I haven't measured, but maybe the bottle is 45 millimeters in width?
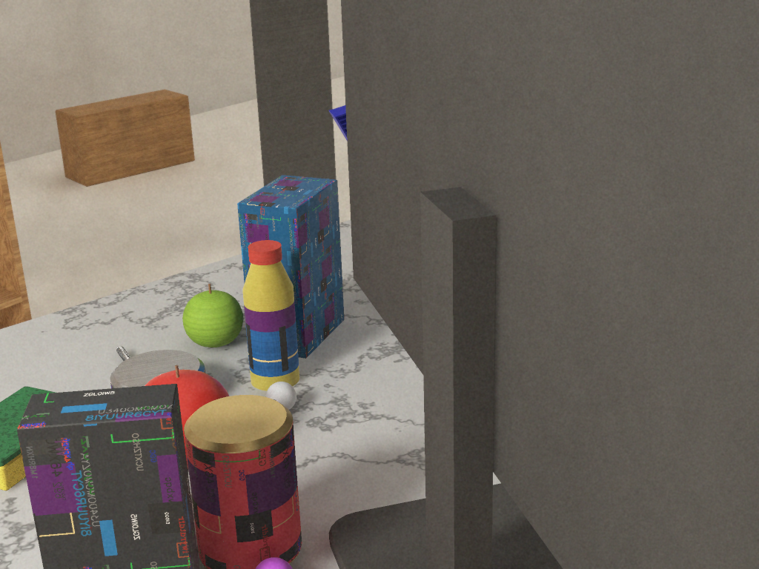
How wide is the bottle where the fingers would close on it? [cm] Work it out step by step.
Distance from the camera ≈ 95.3 cm
Endpoints: (245, 317), (294, 313)
Size in pixels = √((294 − 245)² + (317 − 313)²) = 49 px
Focal length ≈ 1040 px
Actual size = distance from the camera × size in pixels / focal length = 95.3 × 49 / 1040 = 4.5 cm
